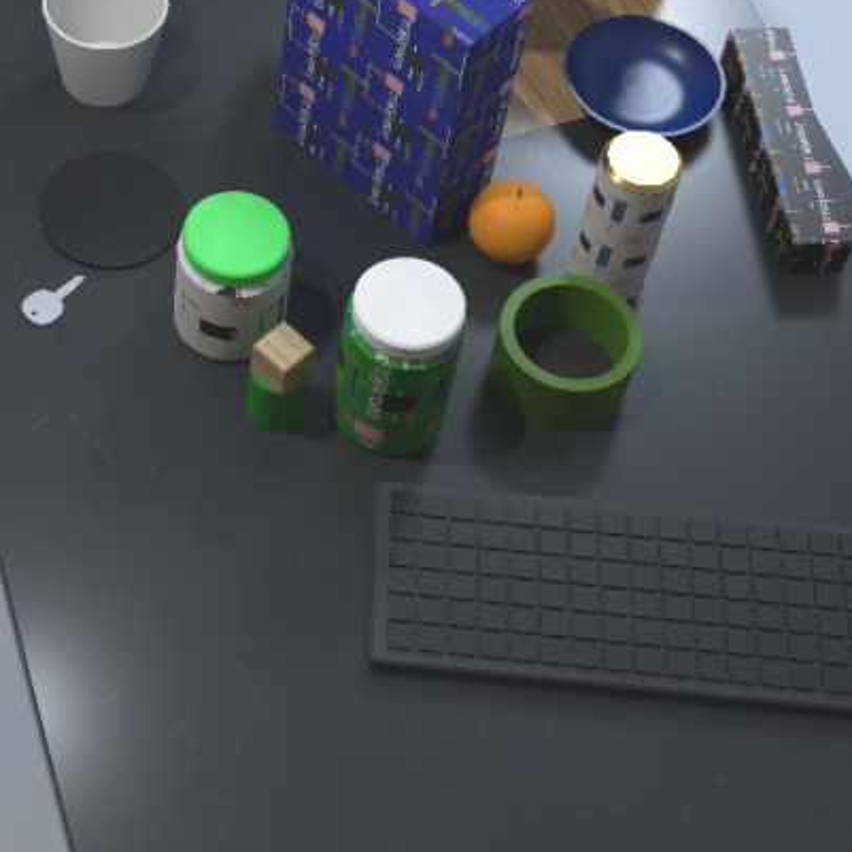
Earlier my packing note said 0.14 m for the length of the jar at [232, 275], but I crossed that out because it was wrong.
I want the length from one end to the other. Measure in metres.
Around 0.12 metres
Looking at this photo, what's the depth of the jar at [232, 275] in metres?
Around 1.43 metres
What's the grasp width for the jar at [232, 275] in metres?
Around 0.07 metres
